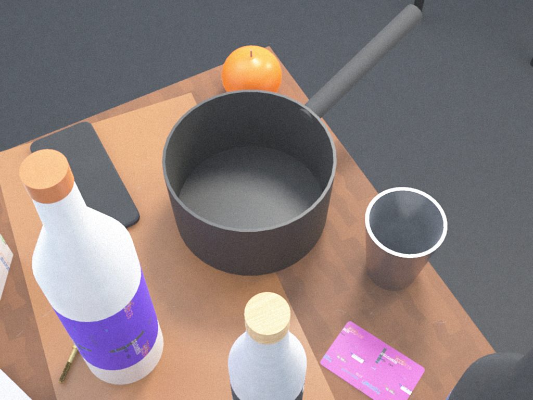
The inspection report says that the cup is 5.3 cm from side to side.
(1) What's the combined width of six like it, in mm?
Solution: 318 mm
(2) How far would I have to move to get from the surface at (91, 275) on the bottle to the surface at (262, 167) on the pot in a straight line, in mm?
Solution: 249 mm
